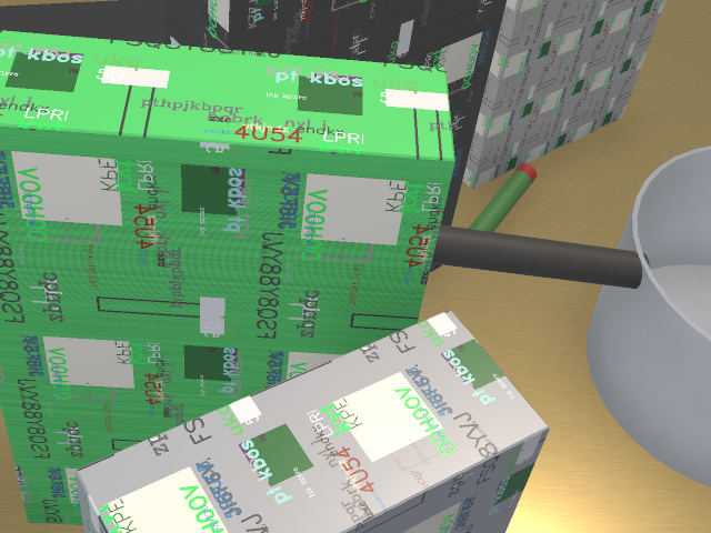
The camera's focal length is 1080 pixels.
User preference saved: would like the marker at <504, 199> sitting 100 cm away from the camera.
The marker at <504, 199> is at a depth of 79 cm.
